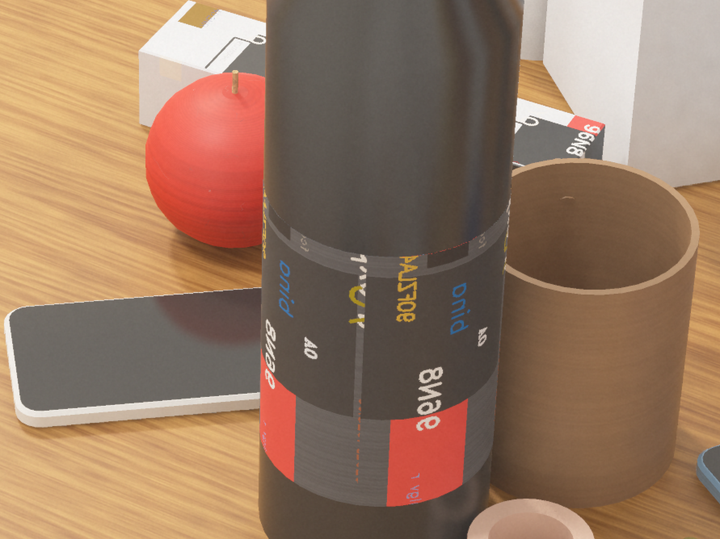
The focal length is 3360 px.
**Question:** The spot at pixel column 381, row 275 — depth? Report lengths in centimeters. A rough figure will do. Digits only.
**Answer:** 116

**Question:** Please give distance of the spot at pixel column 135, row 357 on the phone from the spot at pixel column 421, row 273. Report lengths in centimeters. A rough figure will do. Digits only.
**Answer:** 21

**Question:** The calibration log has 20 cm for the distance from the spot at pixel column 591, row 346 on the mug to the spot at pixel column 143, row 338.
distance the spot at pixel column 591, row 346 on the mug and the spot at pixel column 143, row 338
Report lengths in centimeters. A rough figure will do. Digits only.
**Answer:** 20

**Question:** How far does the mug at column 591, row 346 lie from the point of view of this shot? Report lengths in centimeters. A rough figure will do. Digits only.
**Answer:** 121

